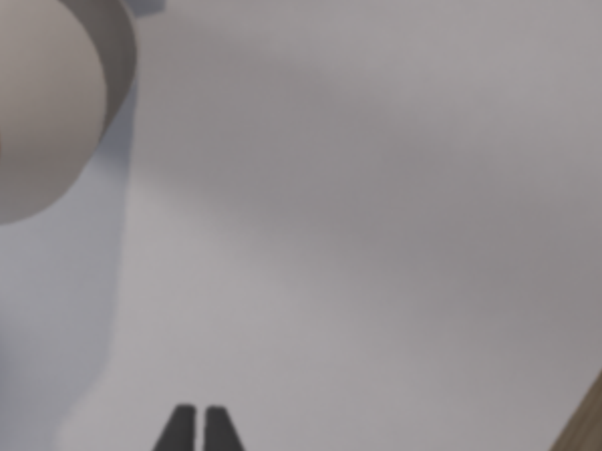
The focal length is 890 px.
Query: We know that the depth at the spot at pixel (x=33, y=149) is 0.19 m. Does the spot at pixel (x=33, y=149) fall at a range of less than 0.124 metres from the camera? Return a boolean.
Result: False
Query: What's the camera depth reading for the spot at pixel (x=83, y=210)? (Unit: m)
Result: 0.326
